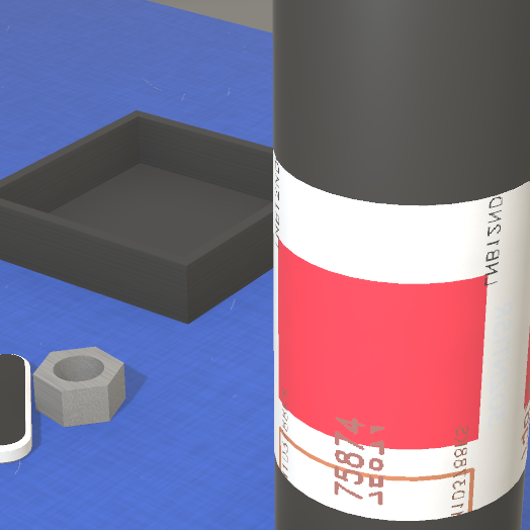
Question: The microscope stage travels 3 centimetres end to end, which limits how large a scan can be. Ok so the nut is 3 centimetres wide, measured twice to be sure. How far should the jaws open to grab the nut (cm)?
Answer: 3 centimetres

